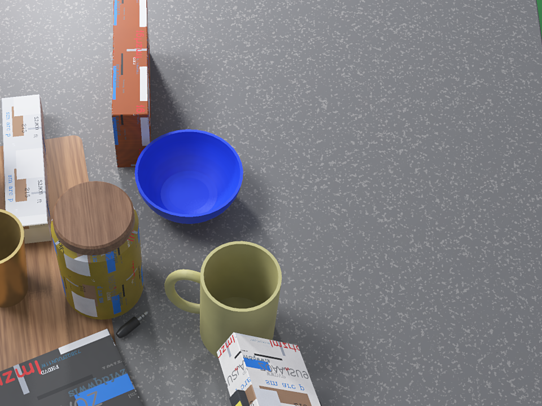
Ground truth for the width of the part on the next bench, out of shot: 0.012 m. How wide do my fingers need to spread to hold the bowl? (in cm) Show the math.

Depth: about 107.5 cm
Opposite edges: (135, 176), (242, 176)
Size in the image = 242 - 135 = 107 px
Focal length: about 990 px
Real size = depth * size in the image / focal length = 107.5 * 107 / 990 = 11.6 cm
